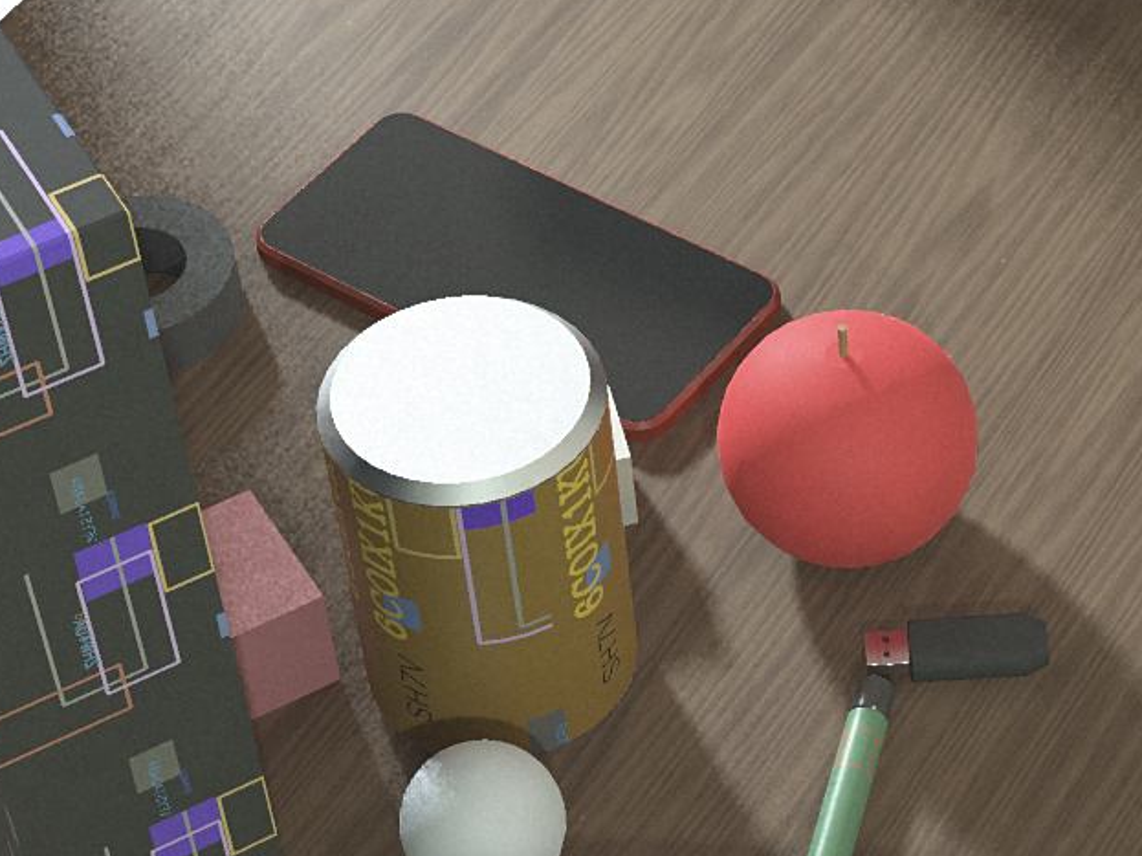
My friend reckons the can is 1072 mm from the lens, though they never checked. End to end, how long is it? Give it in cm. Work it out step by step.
Depth ~ 100.4 cm
Edges: (449, 297), (501, 742)
Apparent size = sqrt((501 - 449)**2 + (742 - 297)**2) = 448 px
Focal length ~ 3840 px
Physical size = depth * apparent size / focal length = 100.4 * 448 / 3840 = 11.7 cm
